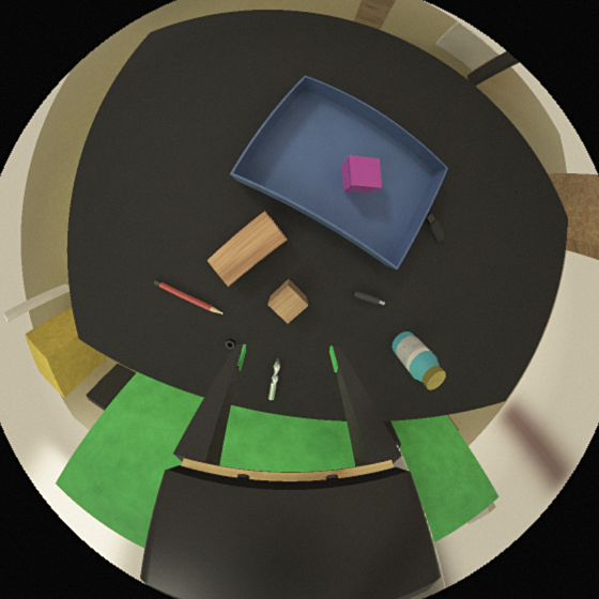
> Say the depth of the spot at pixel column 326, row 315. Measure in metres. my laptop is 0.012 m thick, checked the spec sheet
0.268 m
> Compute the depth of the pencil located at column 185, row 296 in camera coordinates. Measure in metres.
0.244 m
